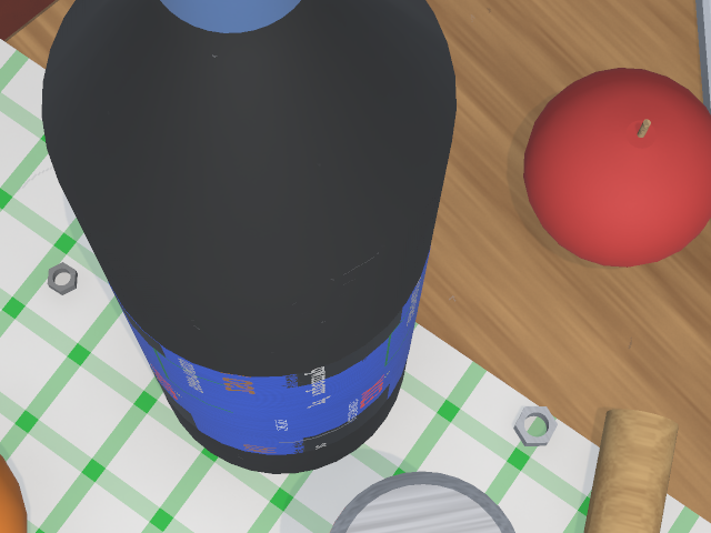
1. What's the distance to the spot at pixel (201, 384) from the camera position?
The camera sees the spot at pixel (201, 384) at a depth of 416 mm.
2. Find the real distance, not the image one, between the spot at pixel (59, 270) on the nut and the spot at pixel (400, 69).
The spot at pixel (59, 270) on the nut and the spot at pixel (400, 69) are 278 mm apart.
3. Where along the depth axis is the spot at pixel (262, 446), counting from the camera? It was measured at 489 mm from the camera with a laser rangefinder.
Measured from the camera, the spot at pixel (262, 446) is 489 mm away.
